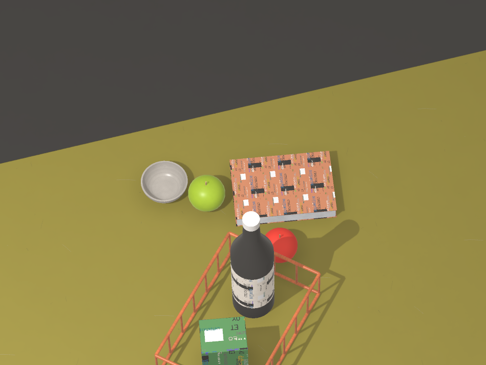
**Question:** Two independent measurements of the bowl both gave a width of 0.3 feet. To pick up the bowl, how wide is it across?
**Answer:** 0.3 feet

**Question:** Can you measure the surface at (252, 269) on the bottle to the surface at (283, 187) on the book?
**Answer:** 1.1 feet

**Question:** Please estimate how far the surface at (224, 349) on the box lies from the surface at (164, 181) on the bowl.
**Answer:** 1.5 feet

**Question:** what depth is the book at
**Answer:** 15.3 feet

